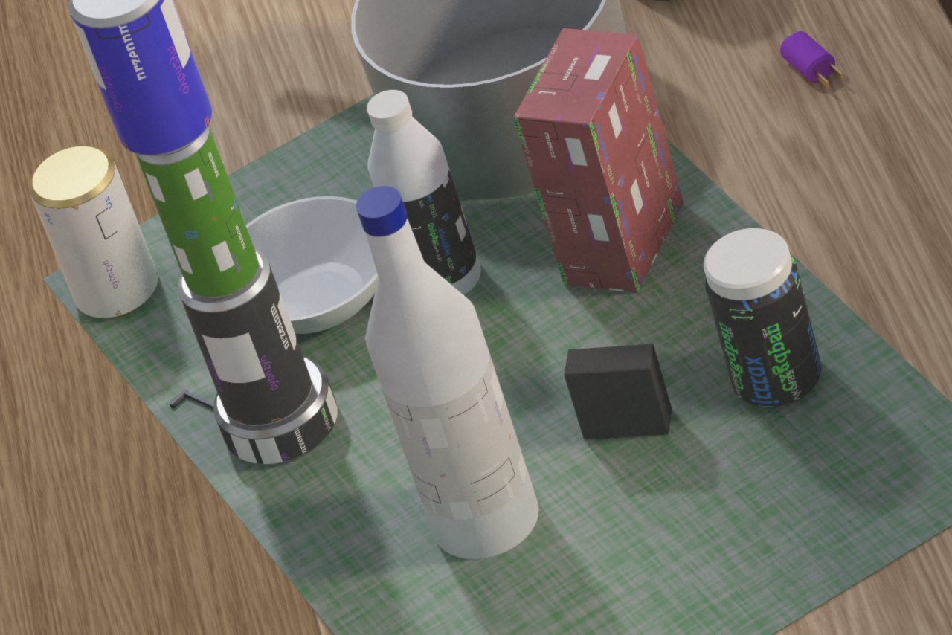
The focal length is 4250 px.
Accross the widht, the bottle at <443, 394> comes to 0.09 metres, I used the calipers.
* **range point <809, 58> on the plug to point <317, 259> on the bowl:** 0.48 metres.
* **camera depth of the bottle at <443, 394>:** 3.39 metres.
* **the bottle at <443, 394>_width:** 0.09 metres.
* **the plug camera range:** 3.84 metres.
